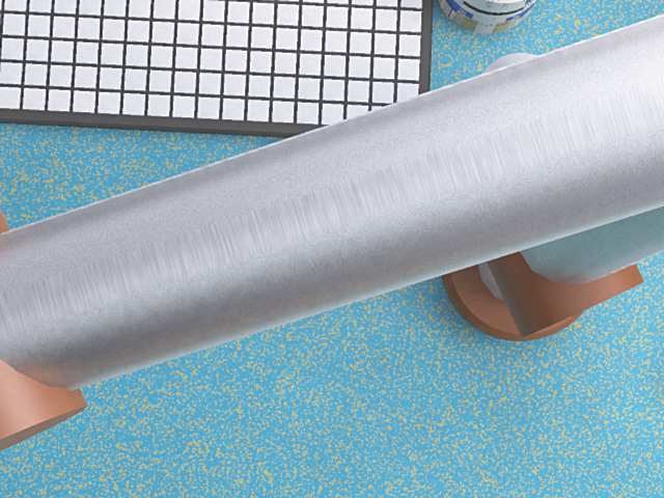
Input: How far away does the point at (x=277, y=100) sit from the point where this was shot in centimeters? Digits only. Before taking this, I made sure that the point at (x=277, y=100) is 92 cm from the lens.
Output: 92
